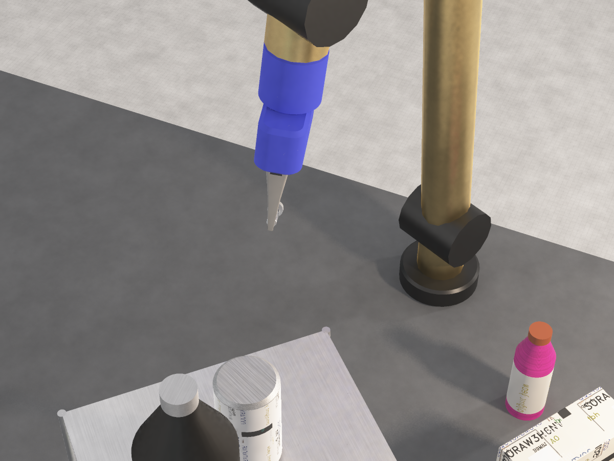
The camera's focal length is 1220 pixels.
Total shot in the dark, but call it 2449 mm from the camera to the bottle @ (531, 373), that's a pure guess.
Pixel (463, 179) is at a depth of 1647 mm.
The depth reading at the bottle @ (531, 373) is 1588 mm.
